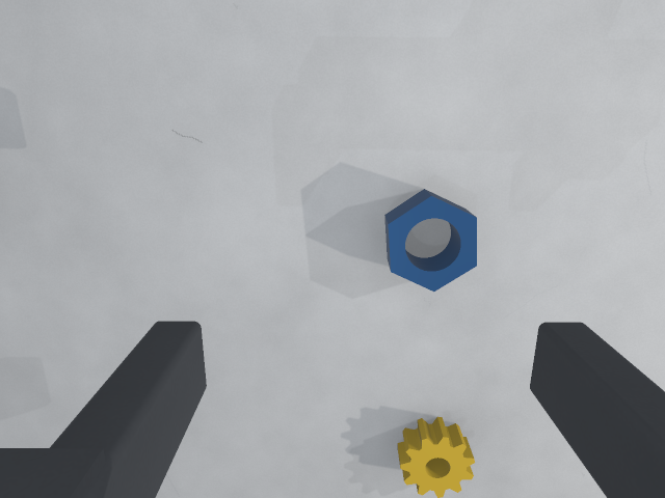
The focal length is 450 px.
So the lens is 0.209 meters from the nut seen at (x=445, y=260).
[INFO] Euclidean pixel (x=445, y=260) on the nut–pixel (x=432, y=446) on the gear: 0.101 meters.
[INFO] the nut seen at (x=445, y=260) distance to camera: 0.209 meters.
